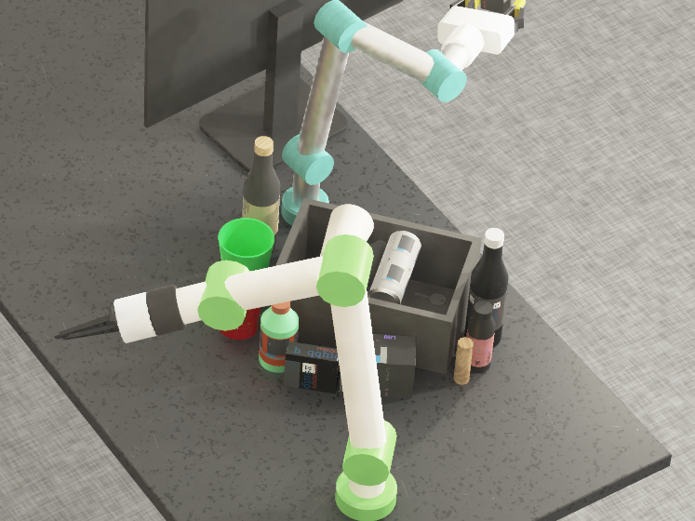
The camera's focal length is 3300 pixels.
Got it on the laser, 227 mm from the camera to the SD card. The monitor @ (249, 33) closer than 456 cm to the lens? No.
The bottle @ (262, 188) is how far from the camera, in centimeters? 536 cm.
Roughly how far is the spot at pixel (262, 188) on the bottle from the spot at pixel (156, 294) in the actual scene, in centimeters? 50 cm.
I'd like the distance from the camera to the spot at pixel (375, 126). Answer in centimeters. 697 cm.
